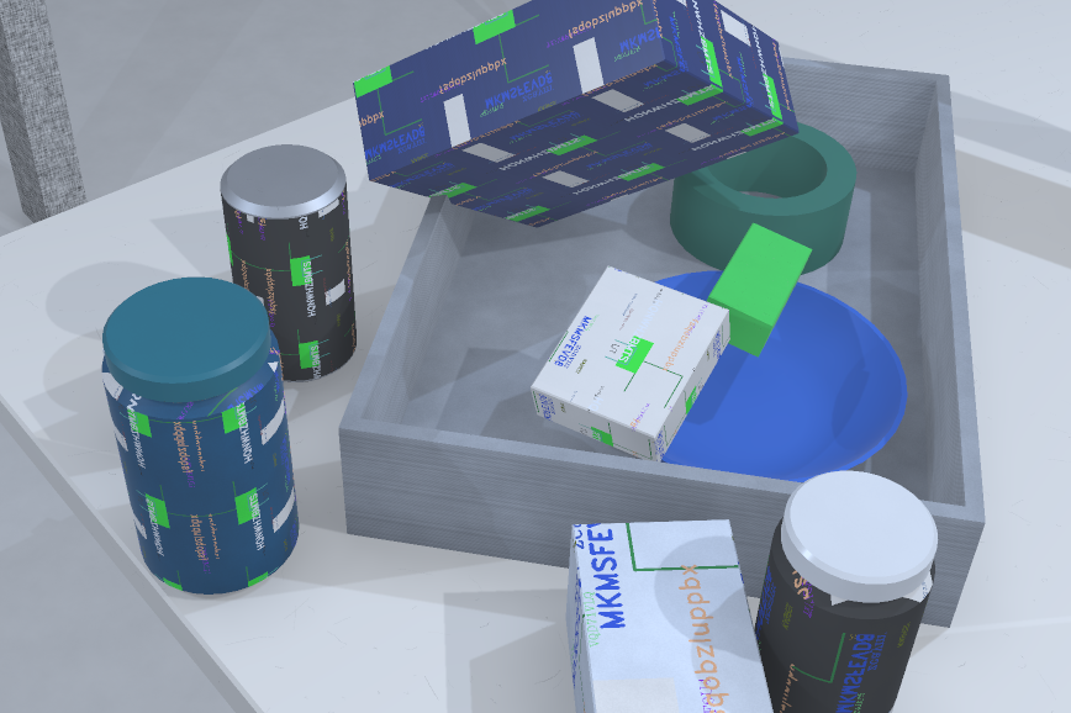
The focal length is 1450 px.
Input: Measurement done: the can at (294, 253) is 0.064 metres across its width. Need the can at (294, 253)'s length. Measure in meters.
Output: 0.133 metres
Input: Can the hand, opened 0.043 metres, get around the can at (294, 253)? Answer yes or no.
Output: No
